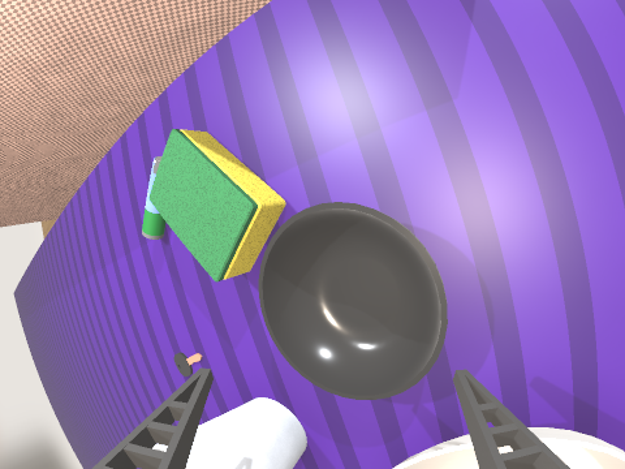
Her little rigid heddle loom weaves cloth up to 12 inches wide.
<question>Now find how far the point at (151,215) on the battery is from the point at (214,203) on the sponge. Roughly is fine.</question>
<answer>4 inches</answer>
